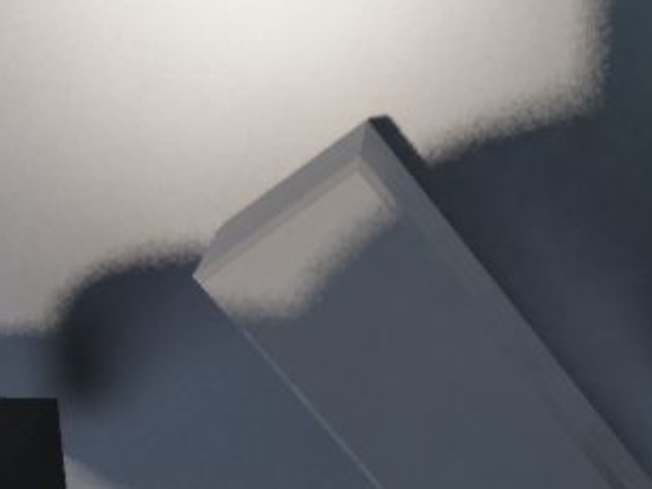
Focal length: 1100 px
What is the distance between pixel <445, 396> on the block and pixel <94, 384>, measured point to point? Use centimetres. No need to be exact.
~5 cm

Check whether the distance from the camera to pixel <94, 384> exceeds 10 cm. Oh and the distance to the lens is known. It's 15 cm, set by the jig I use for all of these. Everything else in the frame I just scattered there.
Yes

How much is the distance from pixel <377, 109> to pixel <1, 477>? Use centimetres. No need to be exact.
~6 cm

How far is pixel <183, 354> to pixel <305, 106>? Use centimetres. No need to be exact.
~4 cm

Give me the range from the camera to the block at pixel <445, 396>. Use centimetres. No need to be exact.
~13 cm

